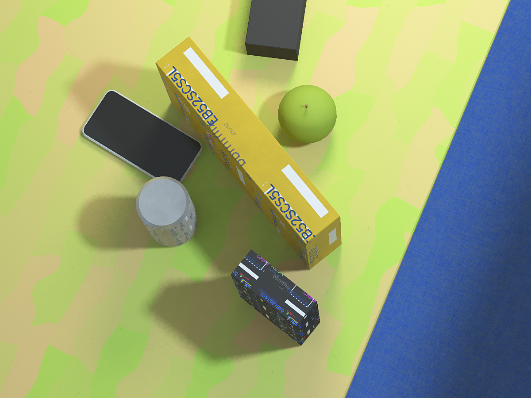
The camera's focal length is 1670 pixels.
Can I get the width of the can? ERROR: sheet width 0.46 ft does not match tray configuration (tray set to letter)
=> 0.2 ft
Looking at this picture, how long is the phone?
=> 0.5 ft
